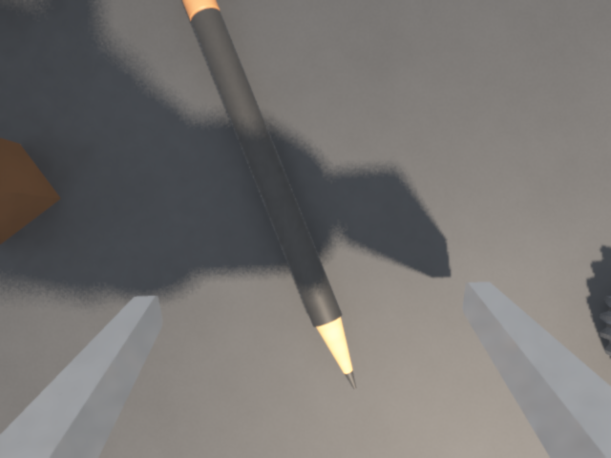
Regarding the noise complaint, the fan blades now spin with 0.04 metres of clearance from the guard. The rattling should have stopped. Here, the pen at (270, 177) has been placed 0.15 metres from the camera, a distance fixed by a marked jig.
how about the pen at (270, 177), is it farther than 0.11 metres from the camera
Yes

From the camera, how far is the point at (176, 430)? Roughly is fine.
0.16 metres

